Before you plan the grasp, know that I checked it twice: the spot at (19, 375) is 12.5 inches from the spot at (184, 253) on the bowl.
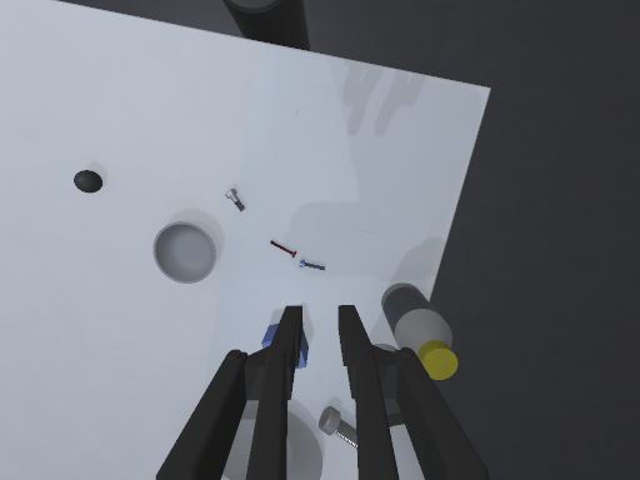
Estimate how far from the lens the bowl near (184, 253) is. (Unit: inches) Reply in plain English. 14.3 inches.
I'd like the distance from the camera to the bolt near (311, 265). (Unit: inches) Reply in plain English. Depth: 14 inches.
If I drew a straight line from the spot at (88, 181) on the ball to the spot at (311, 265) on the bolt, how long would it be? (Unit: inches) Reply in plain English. 10.9 inches
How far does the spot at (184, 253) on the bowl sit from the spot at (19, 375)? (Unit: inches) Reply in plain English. It comes to 12.5 inches.
